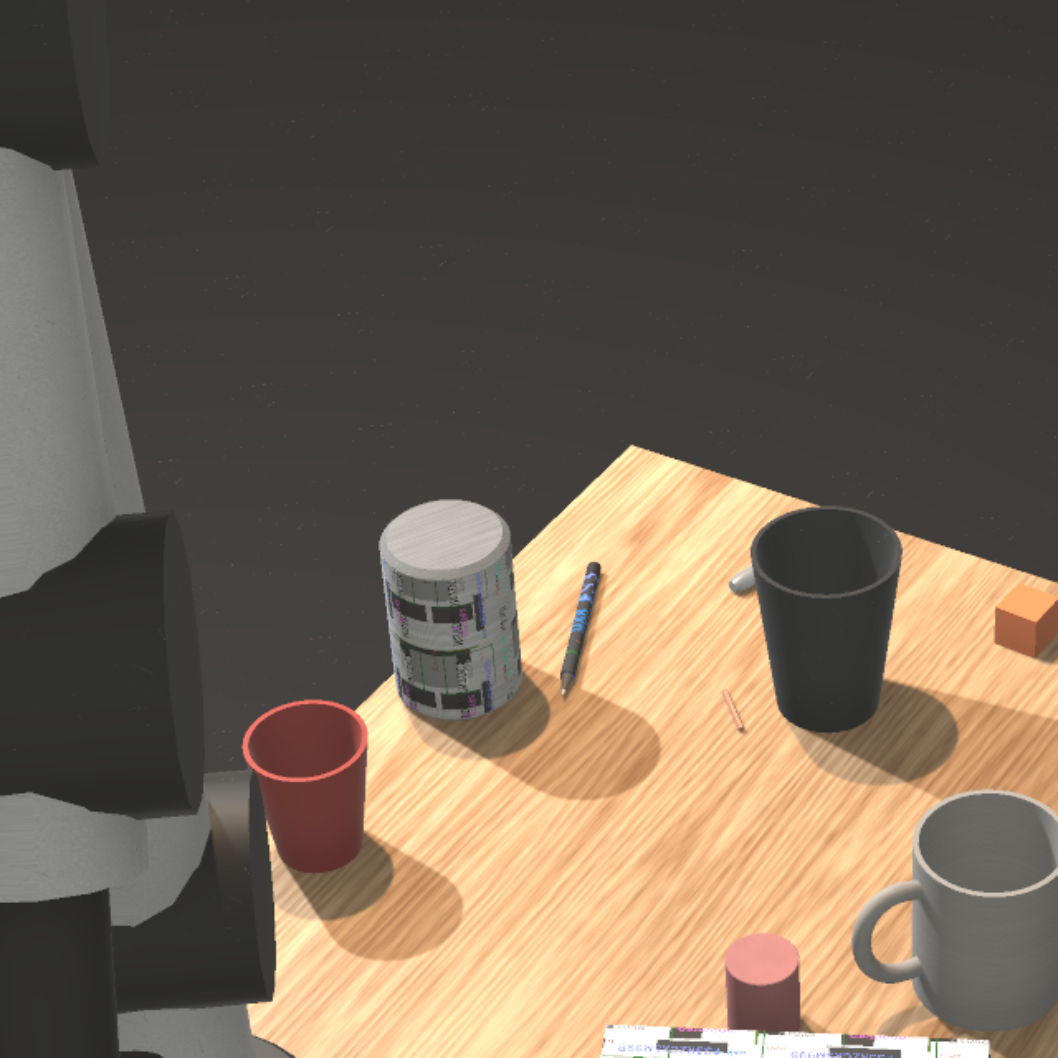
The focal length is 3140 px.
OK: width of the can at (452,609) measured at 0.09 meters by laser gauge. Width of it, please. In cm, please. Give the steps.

True size = 9.0 cm (from the question)
There's nothing to calculate: the width is 9.0 cm.
